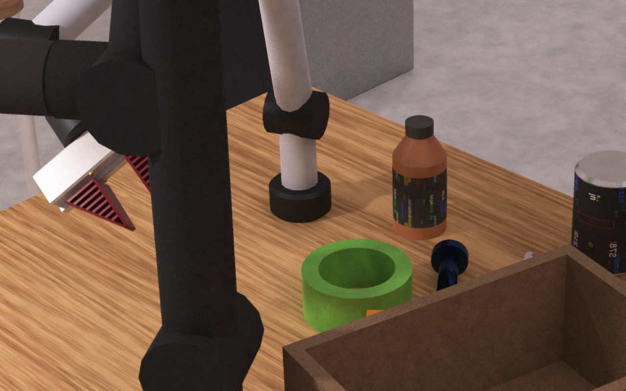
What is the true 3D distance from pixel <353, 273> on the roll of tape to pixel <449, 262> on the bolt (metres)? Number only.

0.1

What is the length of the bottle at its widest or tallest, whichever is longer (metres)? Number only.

0.13

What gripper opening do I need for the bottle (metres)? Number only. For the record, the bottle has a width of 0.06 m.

0.06

